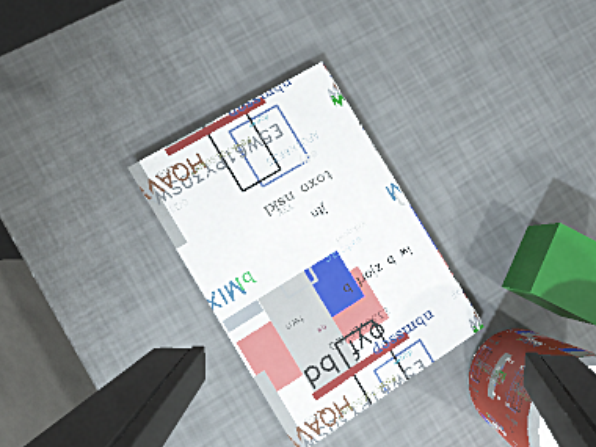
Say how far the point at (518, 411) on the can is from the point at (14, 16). Around 115 centimeters
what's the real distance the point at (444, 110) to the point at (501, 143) Around 5.1 centimeters
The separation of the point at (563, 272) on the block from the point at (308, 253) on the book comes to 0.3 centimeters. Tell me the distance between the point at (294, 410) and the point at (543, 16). Around 35.1 centimeters
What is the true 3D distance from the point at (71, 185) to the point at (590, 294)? Around 35.9 centimeters
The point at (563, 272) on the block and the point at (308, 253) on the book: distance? Roughly 17.2 centimeters. The 0.3 centimeters figure must have the wrong number or unit.
